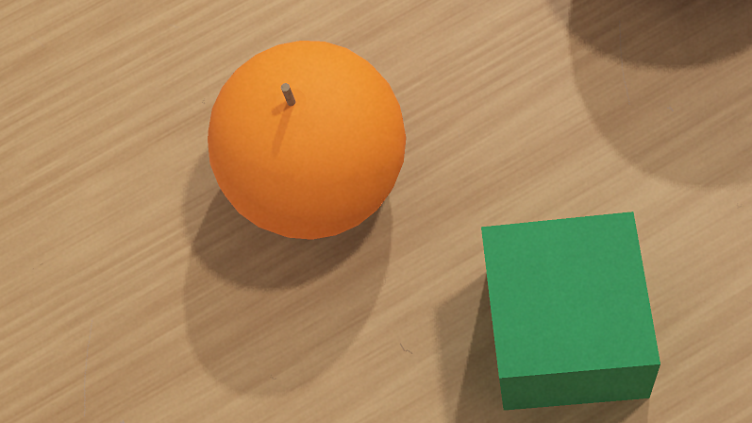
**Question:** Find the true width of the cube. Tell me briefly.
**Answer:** That'd be about 4.1 centimeters.

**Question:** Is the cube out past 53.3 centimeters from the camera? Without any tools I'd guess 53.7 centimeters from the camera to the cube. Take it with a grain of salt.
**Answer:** no

